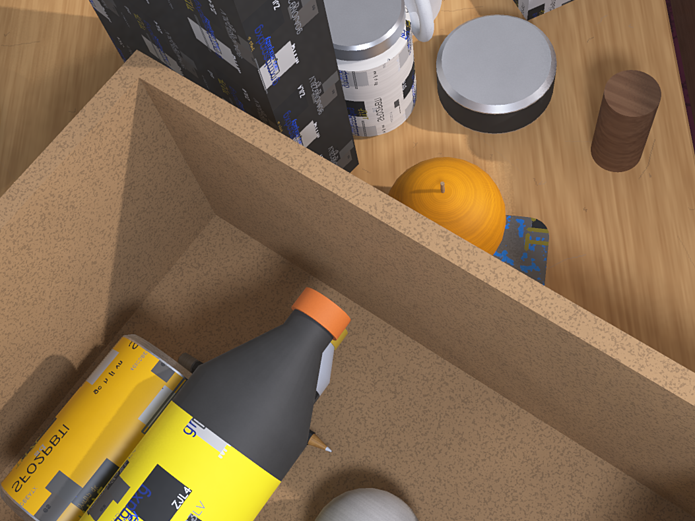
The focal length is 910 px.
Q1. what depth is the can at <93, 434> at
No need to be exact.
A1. About 49 centimeters from the camera.

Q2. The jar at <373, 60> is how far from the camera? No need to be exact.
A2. Maybe 59 centimeters.

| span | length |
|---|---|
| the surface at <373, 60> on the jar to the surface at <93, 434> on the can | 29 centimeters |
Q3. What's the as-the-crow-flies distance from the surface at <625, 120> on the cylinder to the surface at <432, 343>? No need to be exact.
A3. It comes to 19 centimeters.

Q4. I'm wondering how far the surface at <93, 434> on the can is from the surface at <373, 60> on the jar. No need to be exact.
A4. Straight line: 29 centimeters.

